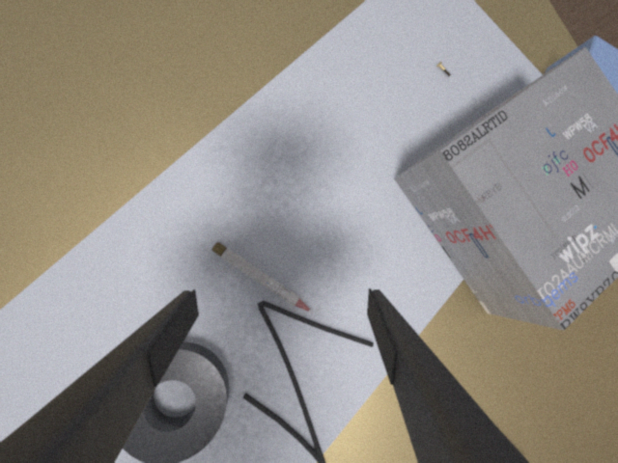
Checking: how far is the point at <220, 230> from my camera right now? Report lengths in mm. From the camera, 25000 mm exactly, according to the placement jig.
That 25000 mm doesn't fit this picture. I'd estimate 228 mm.
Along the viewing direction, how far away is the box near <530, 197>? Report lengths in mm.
Maybe 198 mm.
